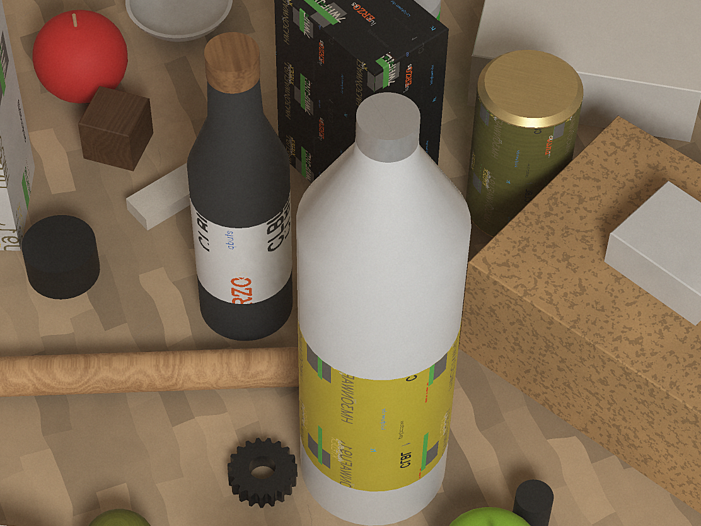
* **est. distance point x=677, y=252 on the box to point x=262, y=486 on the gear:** 0.279 m
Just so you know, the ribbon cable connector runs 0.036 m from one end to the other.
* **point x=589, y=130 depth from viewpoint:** 1.237 m
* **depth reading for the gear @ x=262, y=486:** 1.047 m
